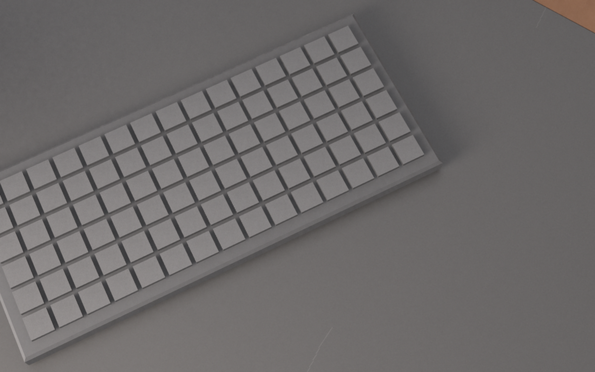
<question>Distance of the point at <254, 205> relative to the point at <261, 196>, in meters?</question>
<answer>Around 0.008 meters.</answer>
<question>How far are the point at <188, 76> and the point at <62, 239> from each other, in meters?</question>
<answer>approx 0.149 meters</answer>
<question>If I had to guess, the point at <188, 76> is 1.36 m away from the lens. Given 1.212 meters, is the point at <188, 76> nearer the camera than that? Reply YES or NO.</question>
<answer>YES.</answer>
